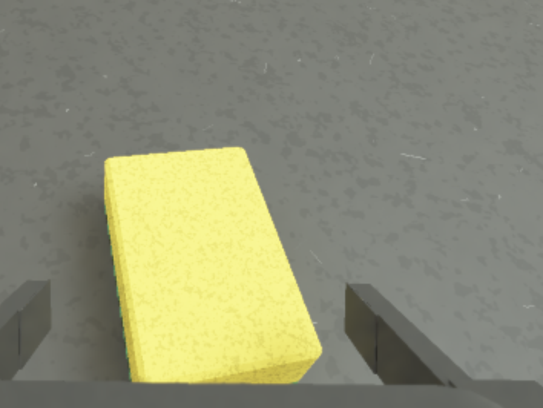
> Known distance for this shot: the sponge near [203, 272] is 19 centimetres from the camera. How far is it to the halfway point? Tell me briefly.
Going by the figure you gave, it's 9.5 centimetres.
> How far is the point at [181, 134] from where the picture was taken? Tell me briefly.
The camera is 27.4 centimetres from the point at [181, 134].
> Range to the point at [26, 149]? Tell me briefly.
It's 24.2 centimetres away.
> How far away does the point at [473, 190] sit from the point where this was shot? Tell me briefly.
30.2 centimetres.
